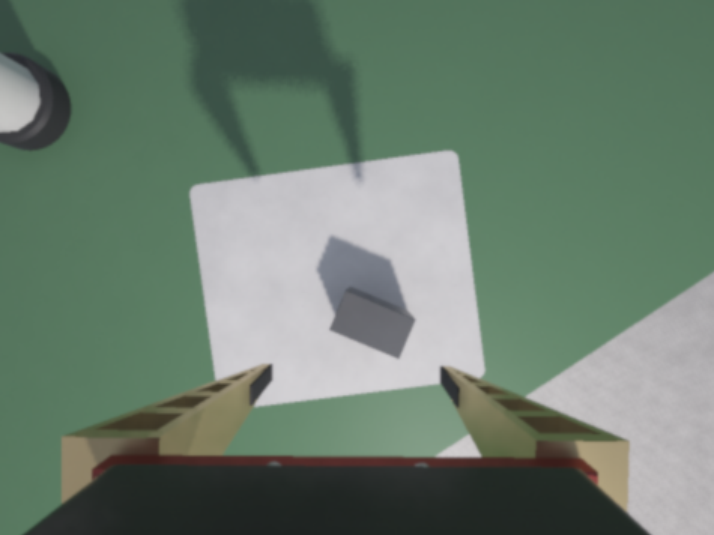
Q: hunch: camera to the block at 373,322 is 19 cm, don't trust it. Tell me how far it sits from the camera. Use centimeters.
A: approx. 24 cm
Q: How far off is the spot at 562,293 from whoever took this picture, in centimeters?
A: approx. 28.5 cm
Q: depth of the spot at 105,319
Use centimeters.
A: approx. 30.9 cm
